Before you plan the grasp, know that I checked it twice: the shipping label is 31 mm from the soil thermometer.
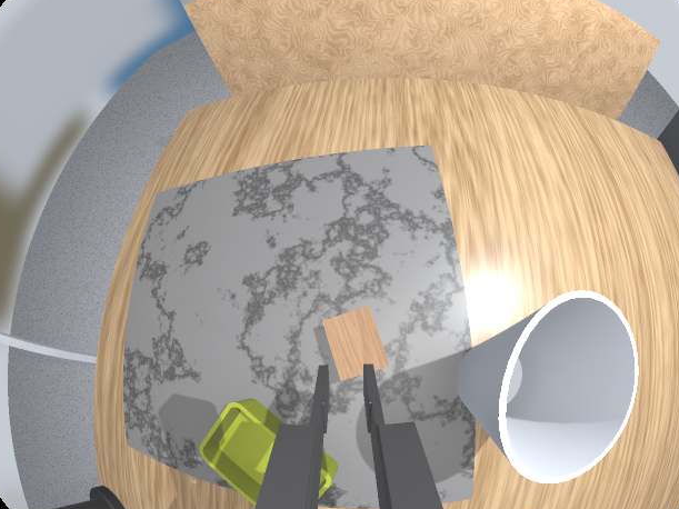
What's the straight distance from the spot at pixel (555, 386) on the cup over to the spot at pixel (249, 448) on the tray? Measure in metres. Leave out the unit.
0.239
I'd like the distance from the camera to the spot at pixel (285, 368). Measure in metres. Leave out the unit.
0.2
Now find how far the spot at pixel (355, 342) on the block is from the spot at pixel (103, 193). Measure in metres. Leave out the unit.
2.389
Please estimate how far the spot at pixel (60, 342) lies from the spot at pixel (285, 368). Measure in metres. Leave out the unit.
2.247
